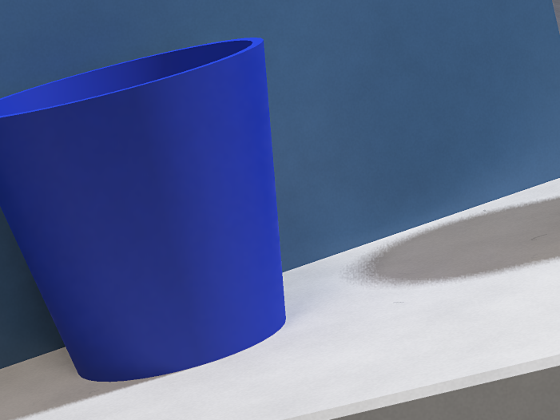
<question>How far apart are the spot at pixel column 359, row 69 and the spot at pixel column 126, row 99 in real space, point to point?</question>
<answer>Between the spot at pixel column 359, row 69 and the spot at pixel column 126, row 99, the distance is 14 cm.</answer>
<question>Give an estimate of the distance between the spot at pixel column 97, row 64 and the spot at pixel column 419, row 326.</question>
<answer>The vector from the spot at pixel column 97, row 64 to the spot at pixel column 419, row 326 has a length of 14 cm.</answer>
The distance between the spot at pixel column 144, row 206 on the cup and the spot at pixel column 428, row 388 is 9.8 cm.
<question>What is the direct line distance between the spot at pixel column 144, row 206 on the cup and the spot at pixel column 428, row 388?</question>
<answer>The straight-line distance between the spot at pixel column 144, row 206 on the cup and the spot at pixel column 428, row 388 is 9.8 cm.</answer>
